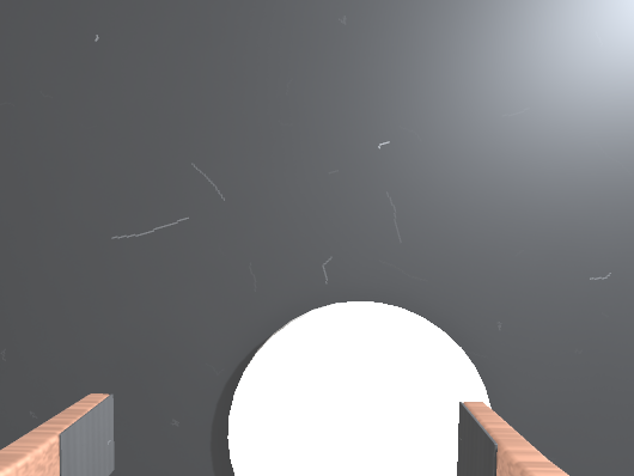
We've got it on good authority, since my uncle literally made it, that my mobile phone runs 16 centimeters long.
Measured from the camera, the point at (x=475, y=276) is 12.9 centimeters away.
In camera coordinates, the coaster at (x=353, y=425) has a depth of 12.4 centimeters.
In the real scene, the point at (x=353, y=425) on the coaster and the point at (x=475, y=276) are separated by 6.8 centimeters, point to point.
